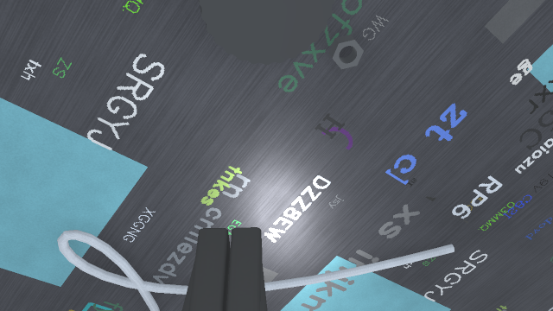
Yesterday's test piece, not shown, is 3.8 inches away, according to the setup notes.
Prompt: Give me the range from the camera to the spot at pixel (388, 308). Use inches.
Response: About 13.5 inches

